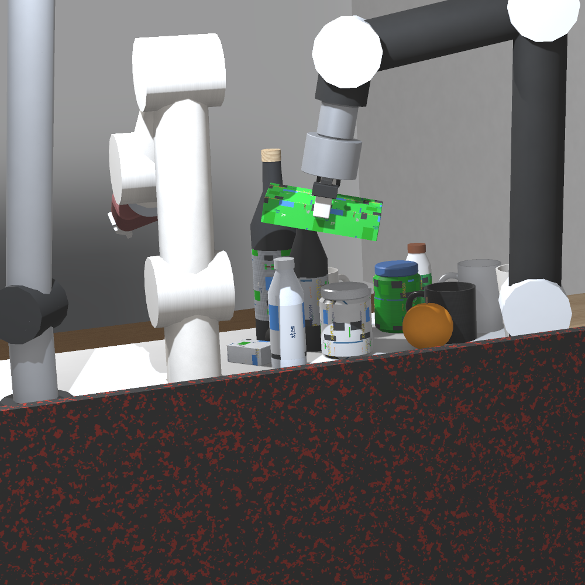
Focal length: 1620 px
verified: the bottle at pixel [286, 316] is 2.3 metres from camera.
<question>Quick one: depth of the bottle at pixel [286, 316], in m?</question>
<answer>From what you told me, 2.3 metres.</answer>
